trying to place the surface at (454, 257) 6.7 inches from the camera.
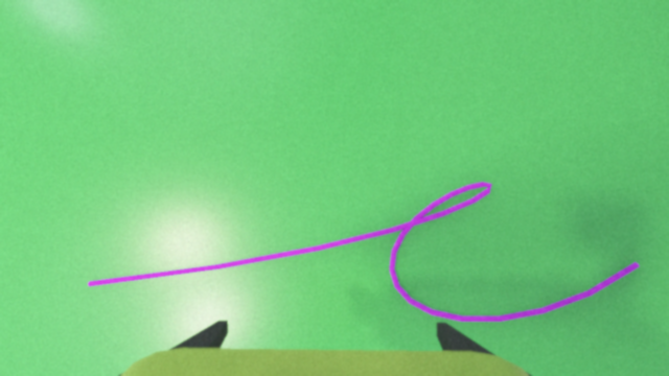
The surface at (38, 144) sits 10.8 inches from the camera.
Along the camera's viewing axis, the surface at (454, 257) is 9.9 inches out.
